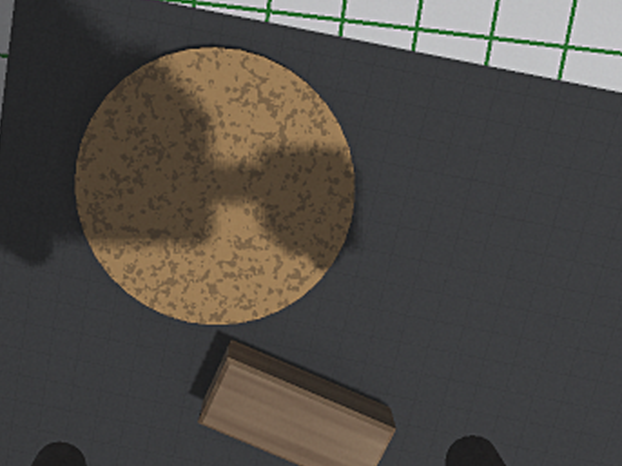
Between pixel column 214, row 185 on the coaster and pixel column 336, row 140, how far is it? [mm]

41

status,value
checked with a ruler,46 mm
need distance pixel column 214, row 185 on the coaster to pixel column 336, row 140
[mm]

46

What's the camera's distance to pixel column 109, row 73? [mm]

280

